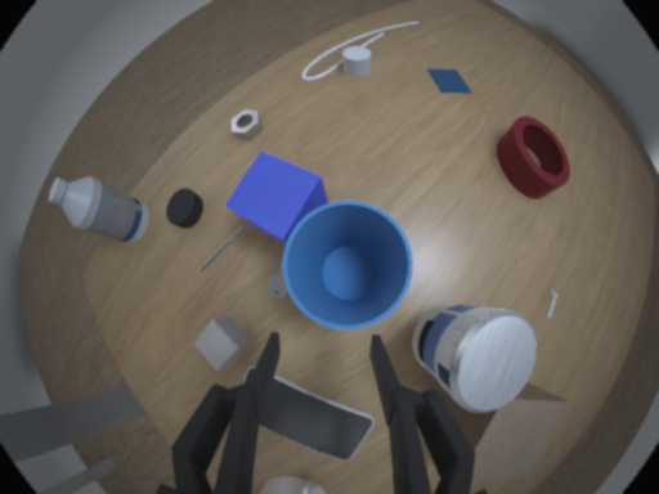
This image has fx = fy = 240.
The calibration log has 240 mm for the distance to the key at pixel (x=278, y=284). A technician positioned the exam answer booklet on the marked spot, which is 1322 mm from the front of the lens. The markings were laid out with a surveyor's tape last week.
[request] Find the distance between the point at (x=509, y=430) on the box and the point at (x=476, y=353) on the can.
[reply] Straight line: 96 mm.
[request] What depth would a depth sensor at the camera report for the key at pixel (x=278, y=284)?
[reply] That's 240 mm.
